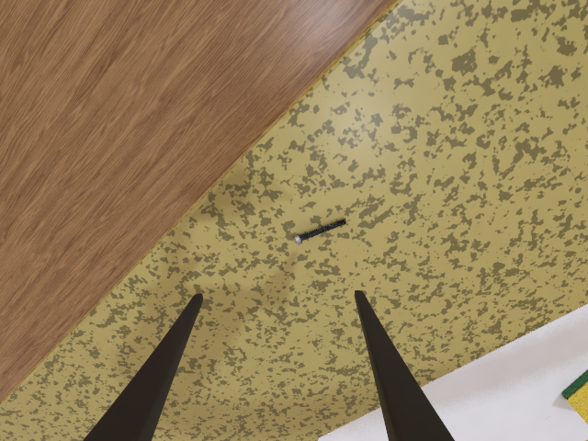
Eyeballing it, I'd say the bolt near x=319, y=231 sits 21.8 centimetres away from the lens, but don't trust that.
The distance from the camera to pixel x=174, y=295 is 23.8 centimetres.
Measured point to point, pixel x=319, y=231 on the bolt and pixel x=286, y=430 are 24.4 centimetres apart.
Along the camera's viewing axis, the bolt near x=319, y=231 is 21.1 centimetres out.
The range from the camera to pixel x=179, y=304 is 24.2 centimetres.
